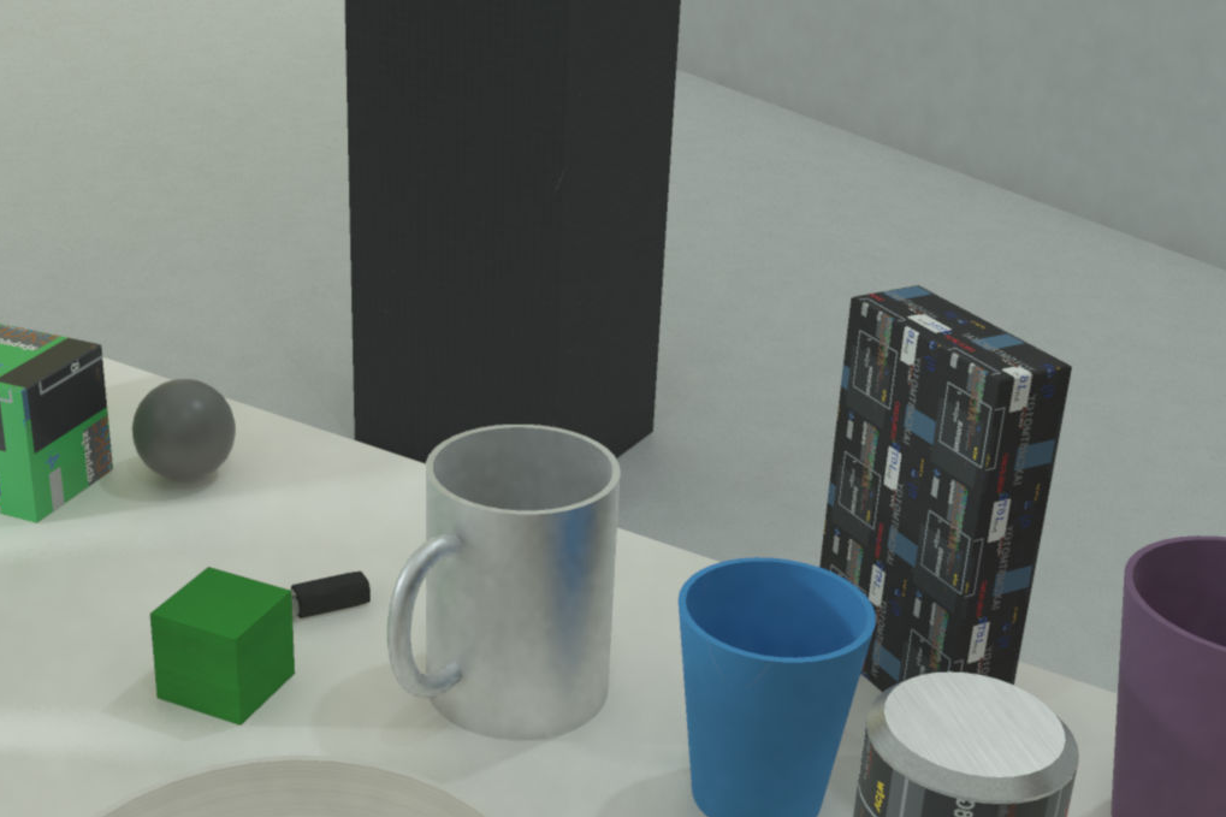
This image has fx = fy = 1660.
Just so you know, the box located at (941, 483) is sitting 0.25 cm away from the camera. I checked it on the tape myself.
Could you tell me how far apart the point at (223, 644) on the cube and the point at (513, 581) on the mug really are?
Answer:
12.9 cm
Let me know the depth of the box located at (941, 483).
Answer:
Roughly 68.4 cm. The 0.25 cm figure must have the wrong number or unit.
